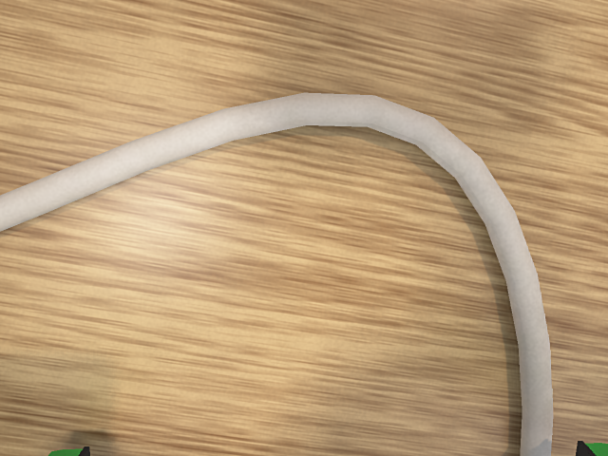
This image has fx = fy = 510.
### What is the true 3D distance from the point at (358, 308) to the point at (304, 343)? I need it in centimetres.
approximately 1.5 centimetres

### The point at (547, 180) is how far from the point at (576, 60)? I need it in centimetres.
approximately 2.7 centimetres

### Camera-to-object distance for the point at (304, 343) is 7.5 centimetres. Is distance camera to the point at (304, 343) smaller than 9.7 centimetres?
yes

